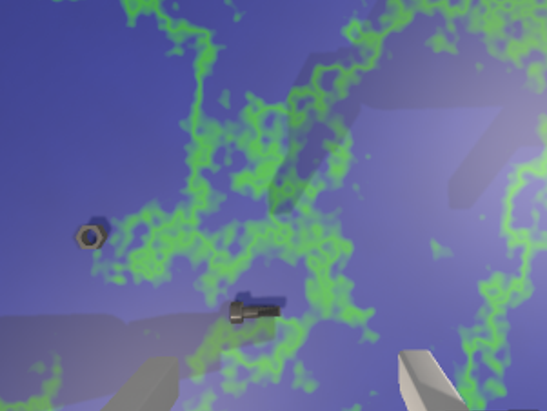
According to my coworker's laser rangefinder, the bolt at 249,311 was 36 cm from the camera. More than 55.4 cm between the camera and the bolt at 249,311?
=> No
